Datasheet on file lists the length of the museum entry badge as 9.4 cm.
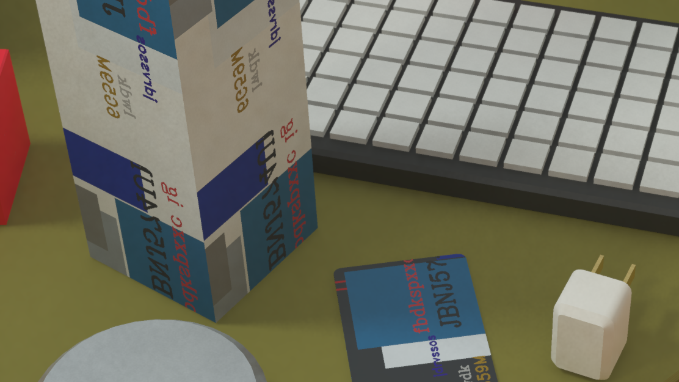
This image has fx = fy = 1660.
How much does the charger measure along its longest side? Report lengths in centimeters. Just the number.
4.5
